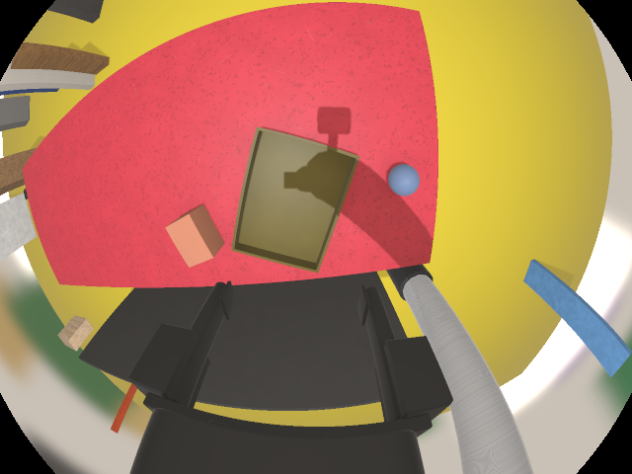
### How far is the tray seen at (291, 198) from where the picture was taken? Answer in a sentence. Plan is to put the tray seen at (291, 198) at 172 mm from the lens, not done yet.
The distance between the lens and the tray seen at (291, 198) is 390 mm.

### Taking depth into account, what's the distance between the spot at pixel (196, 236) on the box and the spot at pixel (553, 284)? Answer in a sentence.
As the crow flies, the spot at pixel (196, 236) on the box to the spot at pixel (553, 284) is 2376 mm.

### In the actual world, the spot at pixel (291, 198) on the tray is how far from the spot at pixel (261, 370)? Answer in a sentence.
The spot at pixel (291, 198) on the tray and the spot at pixel (261, 370) are 548 mm apart.

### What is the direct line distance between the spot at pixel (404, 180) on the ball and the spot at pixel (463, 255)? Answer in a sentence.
The straight-line distance between the spot at pixel (404, 180) on the ball and the spot at pixel (463, 255) is 1290 mm.

